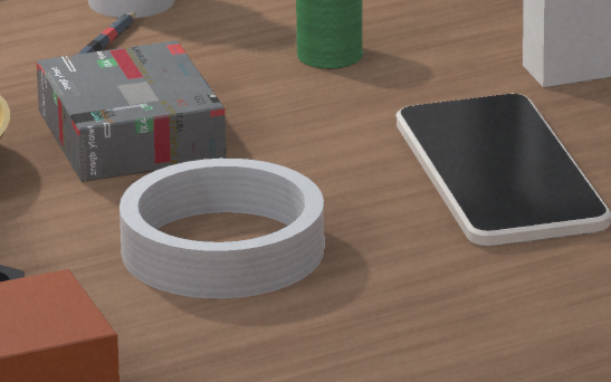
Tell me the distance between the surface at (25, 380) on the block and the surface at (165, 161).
about 0.29m
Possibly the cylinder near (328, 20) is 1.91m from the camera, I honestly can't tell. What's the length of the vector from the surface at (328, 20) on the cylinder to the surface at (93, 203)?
about 0.19m
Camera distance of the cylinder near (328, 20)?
about 1.86m
